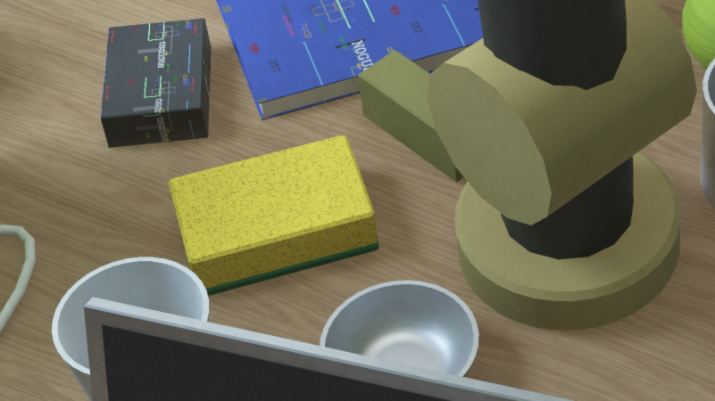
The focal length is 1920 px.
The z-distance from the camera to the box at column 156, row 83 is 126.9 centimetres.
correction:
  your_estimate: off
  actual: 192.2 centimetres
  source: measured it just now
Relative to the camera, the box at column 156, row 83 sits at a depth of 192.2 centimetres.
